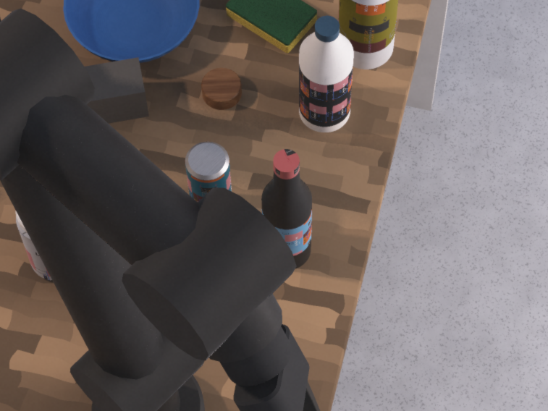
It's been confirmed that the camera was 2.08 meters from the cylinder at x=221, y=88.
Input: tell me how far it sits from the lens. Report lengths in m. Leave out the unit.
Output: 2.08
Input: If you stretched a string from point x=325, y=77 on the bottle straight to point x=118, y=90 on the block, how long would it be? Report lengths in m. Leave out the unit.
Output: 0.28
